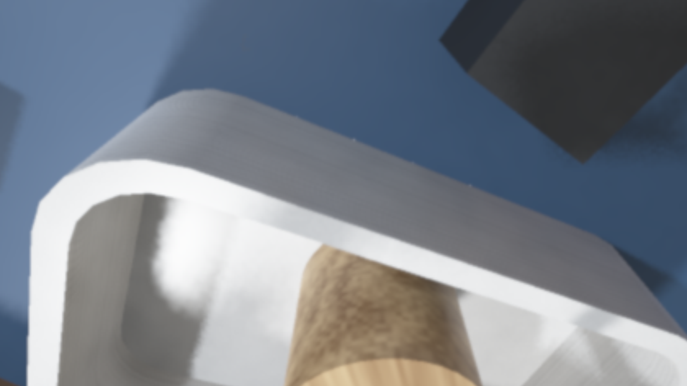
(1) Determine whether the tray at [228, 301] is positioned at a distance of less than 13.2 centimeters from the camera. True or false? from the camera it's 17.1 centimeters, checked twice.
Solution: False
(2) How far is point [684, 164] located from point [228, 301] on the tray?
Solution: It comes to 17.1 centimeters.
